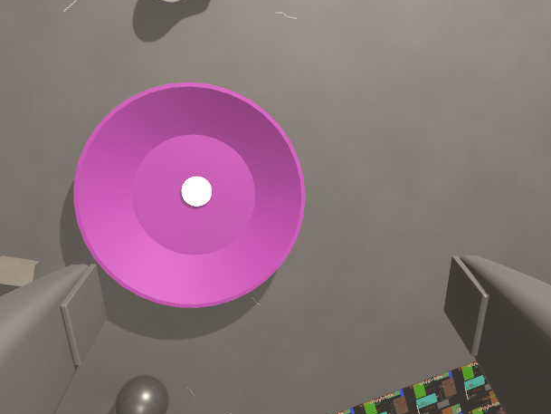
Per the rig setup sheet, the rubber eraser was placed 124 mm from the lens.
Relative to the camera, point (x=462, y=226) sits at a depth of 392 mm.
